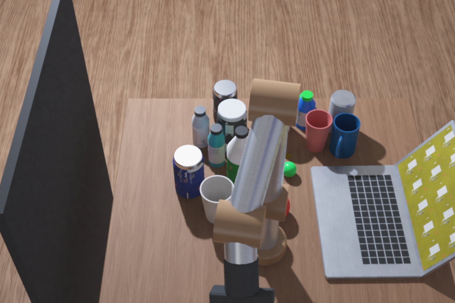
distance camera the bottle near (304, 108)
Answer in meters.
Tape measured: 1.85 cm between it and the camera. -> I think there's been a mix-up: it looks like 1.85m, not 1.85 cm.
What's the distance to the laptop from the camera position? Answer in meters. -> Somewhere near 1.7m.
